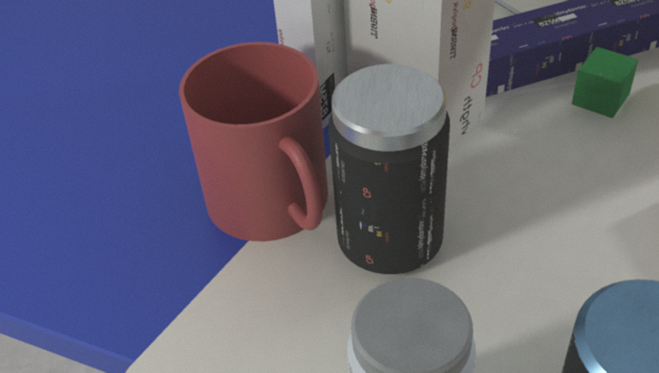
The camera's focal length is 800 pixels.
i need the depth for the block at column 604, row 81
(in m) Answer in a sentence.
The camera depth at the block at column 604, row 81 is 0.617 m.
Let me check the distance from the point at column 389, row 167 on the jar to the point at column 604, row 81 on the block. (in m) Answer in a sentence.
Taking depth into account, the point at column 389, row 167 on the jar and the point at column 604, row 81 on the block are 0.248 m apart.
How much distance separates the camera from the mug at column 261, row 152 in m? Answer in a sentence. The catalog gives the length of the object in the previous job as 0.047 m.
The camera is separated from the mug at column 261, row 152 by 0.505 m.
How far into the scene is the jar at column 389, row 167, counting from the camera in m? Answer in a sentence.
In camera coordinates, the jar at column 389, row 167 has a depth of 0.459 m.
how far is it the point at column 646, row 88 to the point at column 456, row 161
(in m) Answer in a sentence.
Measured in 3D, the distance from the point at column 646, row 88 to the point at column 456, row 161 is 0.182 m.
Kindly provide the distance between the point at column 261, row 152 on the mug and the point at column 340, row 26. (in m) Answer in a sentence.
The segment joining the point at column 261, row 152 on the mug and the point at column 340, row 26 has a length of 0.153 m.
